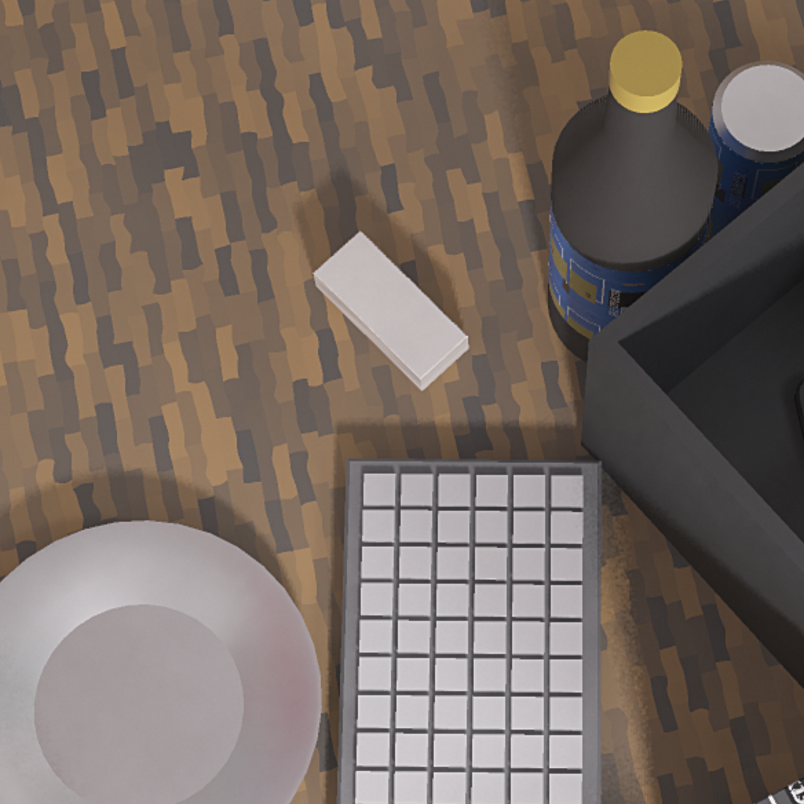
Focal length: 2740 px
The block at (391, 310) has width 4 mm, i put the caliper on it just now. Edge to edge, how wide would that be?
That 4 mm doesn't fit this picture. I'd estimate 4 centimetres.
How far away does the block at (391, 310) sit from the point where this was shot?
Estimated at 141 centimetres.
